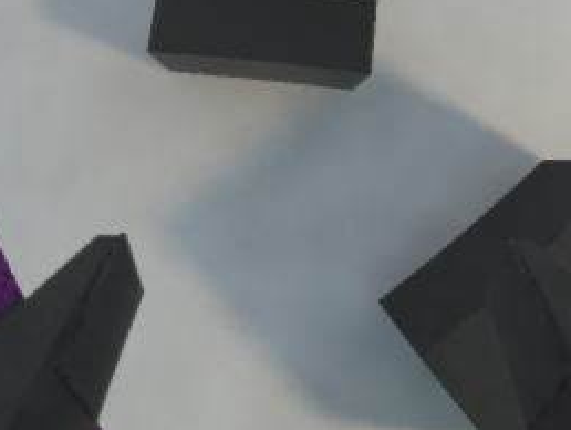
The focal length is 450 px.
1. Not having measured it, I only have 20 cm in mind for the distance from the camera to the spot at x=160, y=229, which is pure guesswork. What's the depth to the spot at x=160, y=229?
about 19.3 cm
